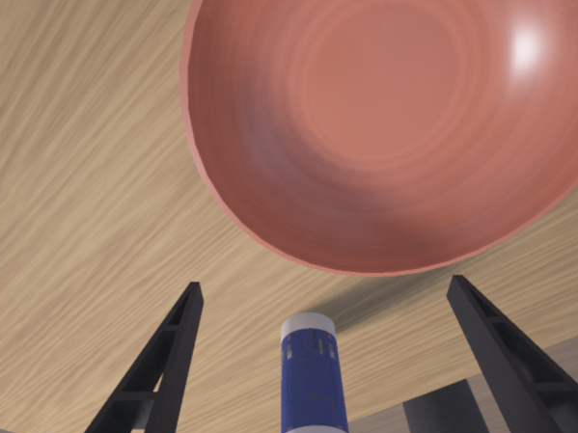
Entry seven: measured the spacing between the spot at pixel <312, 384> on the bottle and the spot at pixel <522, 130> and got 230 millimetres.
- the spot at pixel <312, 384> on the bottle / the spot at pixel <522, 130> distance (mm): 230
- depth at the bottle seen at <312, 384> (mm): 278
